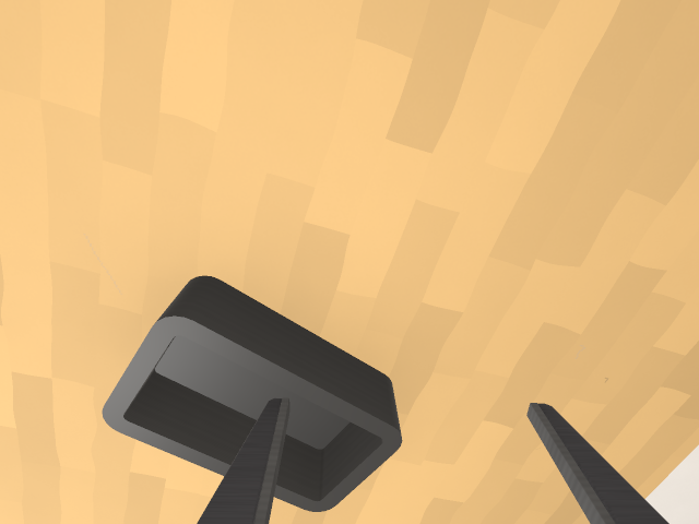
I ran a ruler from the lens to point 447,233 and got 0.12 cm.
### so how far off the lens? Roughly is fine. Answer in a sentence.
That 0.12 cm doesn't fit this picture. I'd estimate 0.12 metres.

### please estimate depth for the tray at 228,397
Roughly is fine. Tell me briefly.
0.15 metres, roughly.

